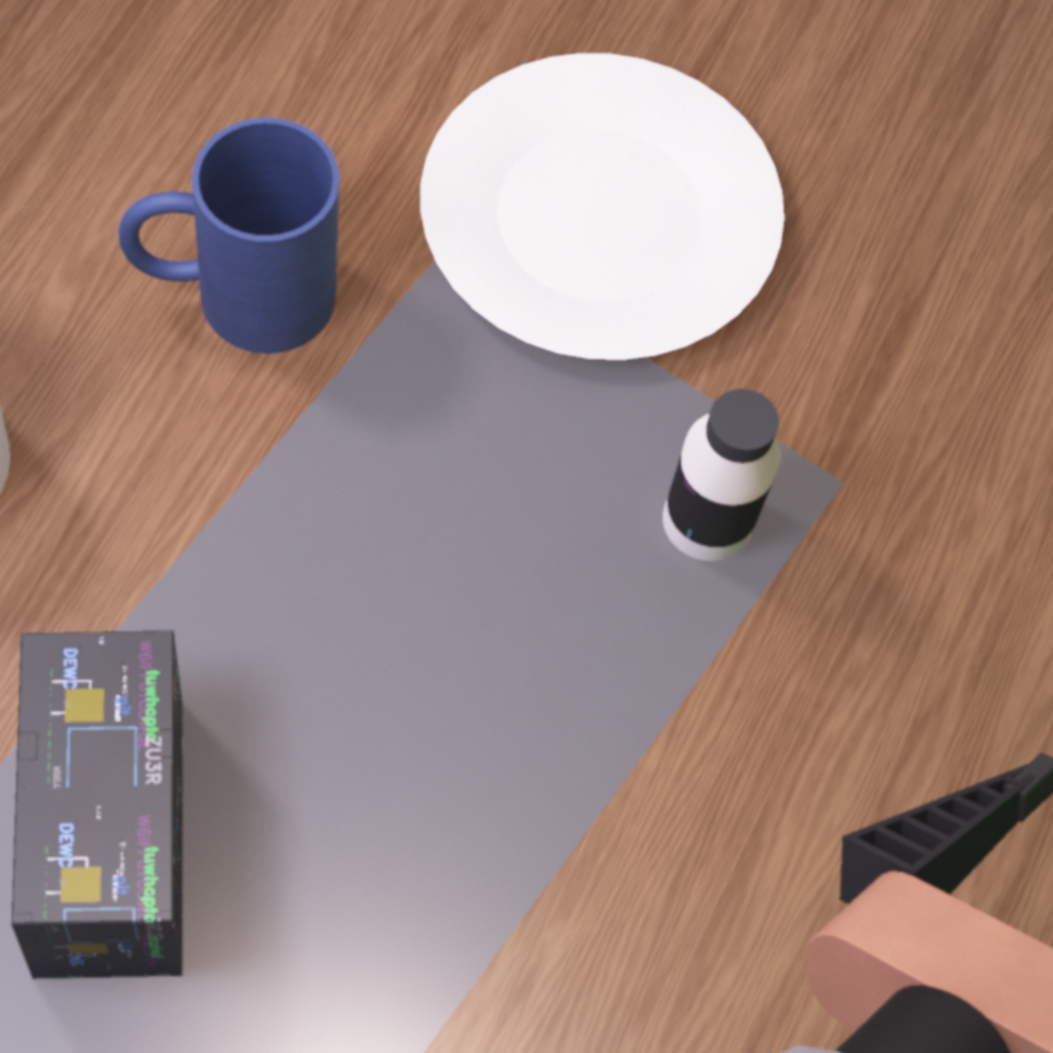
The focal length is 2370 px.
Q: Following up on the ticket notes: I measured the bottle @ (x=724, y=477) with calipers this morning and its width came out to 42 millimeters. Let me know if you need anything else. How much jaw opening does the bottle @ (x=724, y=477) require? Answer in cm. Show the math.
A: Physical size = 4.2 cm (from the question)
So the width is 4.2 cm.
